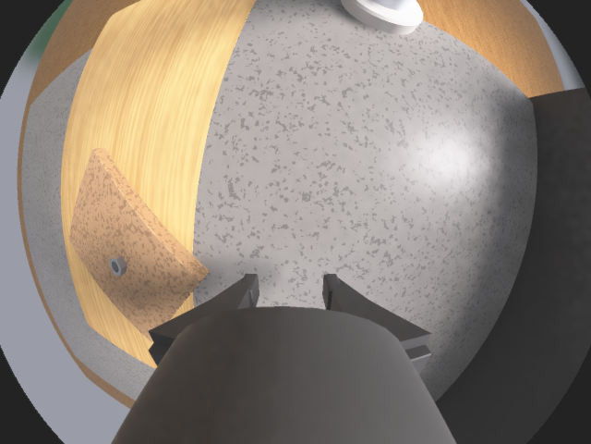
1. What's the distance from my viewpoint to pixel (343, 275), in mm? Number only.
172
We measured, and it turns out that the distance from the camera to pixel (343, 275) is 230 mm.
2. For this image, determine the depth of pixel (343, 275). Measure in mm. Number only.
230
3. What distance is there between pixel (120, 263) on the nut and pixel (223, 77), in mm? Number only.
271
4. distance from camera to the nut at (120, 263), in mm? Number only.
191
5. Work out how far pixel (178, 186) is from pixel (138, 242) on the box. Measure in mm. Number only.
90
